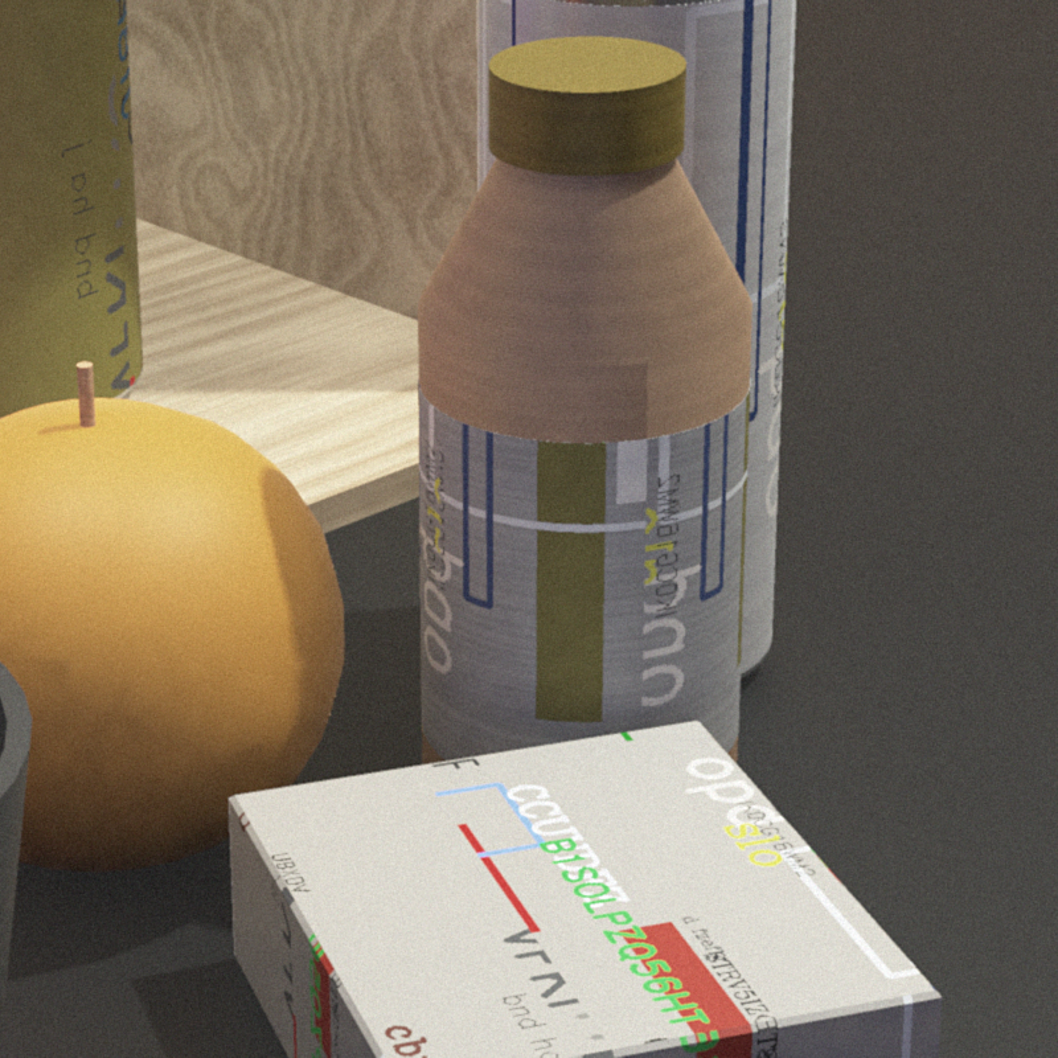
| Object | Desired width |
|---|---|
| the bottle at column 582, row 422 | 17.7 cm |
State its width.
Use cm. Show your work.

Distance ≈ 51.9 cm
Endpoints: (418, 400), (749, 400)
Size in the image = 749 - 418 = 331 px
Focal length ≈ 3320 px
Physical size = distance · size in the image / focal length = 51.9 · 331 / 3320 = 5.2 cm
